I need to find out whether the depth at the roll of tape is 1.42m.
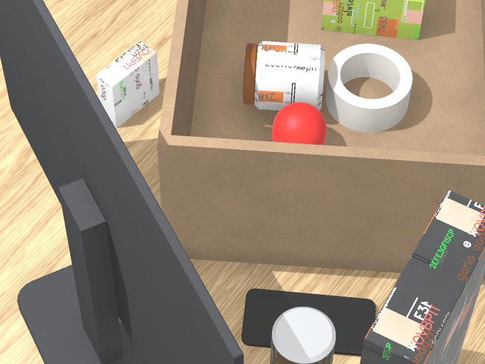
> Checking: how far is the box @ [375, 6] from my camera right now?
1.69m
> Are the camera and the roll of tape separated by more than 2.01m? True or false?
false
